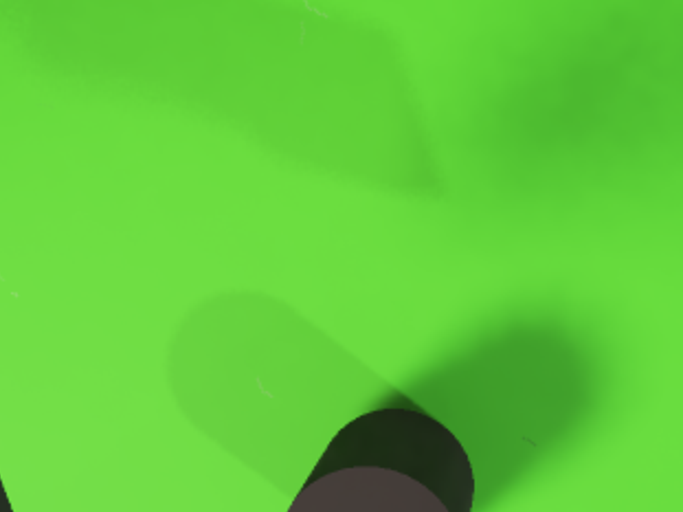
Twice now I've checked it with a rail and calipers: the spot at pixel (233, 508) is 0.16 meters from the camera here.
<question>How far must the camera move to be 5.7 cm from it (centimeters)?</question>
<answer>10.3</answer>
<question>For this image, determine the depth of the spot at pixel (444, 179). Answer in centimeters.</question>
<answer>14.6</answer>
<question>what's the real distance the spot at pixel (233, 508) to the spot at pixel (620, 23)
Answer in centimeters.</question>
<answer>9.6</answer>
